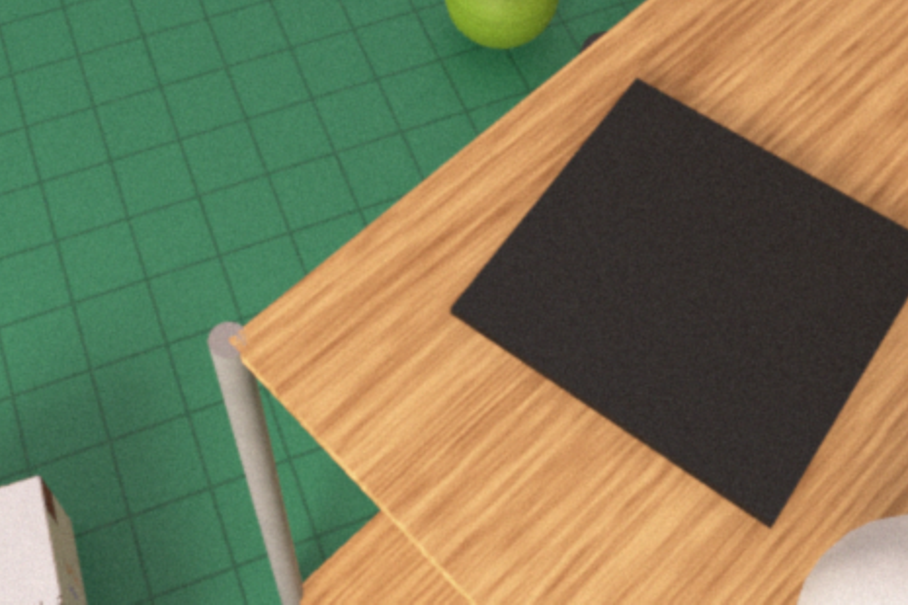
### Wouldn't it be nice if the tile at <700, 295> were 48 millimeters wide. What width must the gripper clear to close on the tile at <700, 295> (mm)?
roughly 95 millimeters

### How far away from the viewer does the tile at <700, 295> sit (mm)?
roughly 342 millimeters

